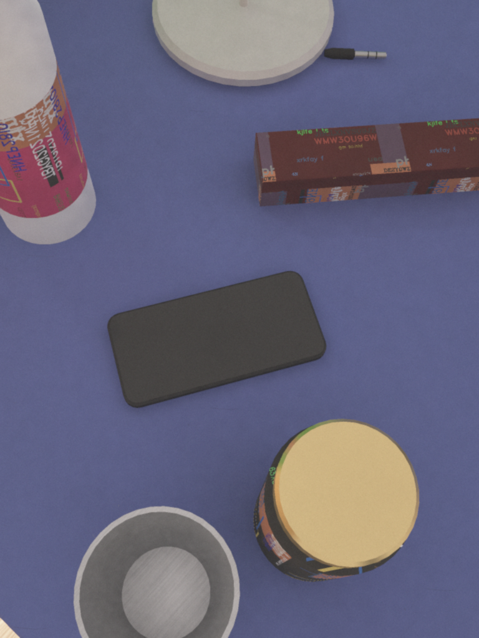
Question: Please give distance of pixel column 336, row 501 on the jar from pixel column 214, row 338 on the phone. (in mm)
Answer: 201 millimetres

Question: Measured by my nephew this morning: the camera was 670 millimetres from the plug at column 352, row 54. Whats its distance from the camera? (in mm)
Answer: 670 millimetres

